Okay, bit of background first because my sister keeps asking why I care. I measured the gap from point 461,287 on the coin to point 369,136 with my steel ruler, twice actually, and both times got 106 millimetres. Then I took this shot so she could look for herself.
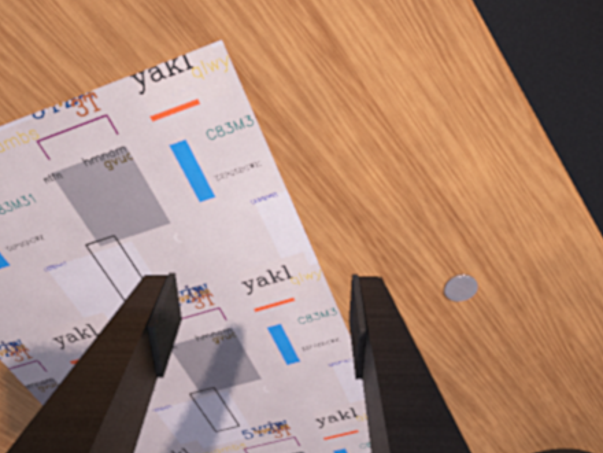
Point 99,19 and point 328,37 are 98 millimetres apart.
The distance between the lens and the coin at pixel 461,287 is 273 millimetres.
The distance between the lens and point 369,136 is 227 millimetres.
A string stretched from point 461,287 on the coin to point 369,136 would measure 106 millimetres.
